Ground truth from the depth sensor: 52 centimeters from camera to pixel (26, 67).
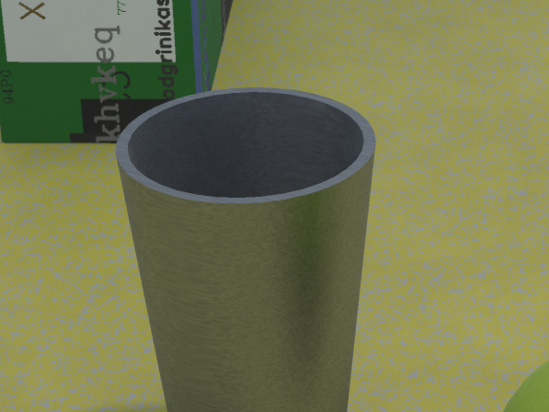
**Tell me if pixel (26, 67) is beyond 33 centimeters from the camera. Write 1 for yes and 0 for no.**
1

